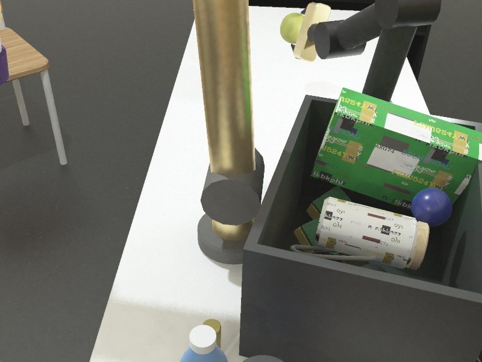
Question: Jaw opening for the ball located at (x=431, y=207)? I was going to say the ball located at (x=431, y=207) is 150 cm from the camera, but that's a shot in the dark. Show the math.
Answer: Distance from the camera: about 79.9 cm
Edges: (414, 197), (449, 215)
Span in pixels = sqrt((449 - 414)^2 + (215 - 197)^2) = 39 px
Focal length: about 550 px
Real span = distance from the camera * span in pixels / focal length = 79.9 * 39 / 550 = 5.7 cm
